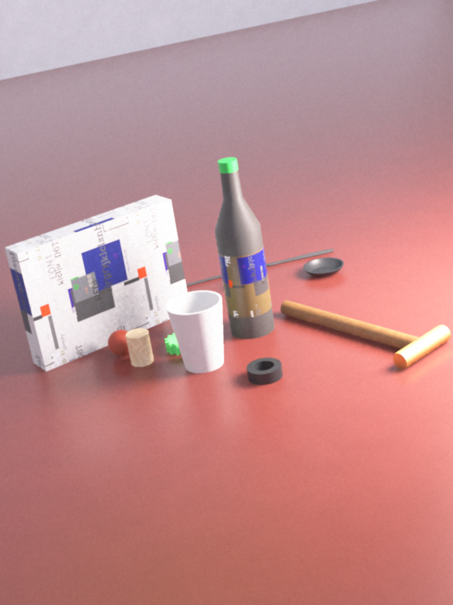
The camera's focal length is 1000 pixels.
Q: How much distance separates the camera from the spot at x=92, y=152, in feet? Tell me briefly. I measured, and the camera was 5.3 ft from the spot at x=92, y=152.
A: It's 5.3 ft.
